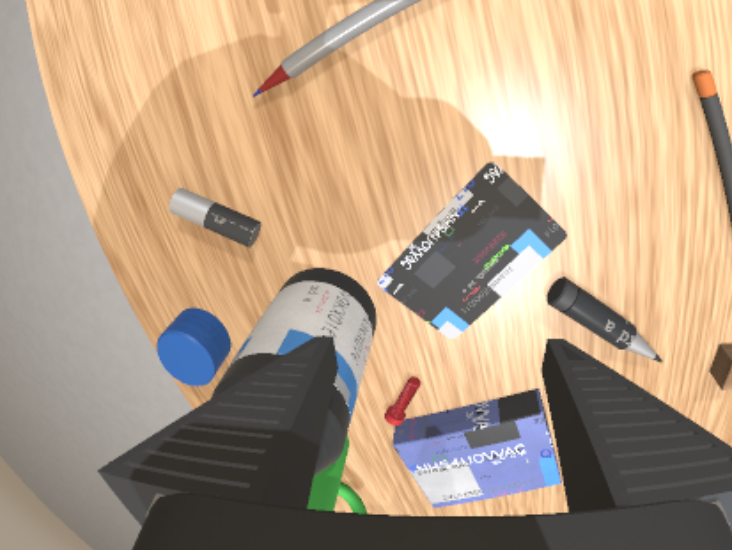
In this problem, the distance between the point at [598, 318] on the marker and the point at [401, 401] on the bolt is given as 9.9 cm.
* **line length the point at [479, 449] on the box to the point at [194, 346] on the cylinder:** 14.5 cm
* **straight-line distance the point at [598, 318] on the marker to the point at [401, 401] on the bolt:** 9.9 cm
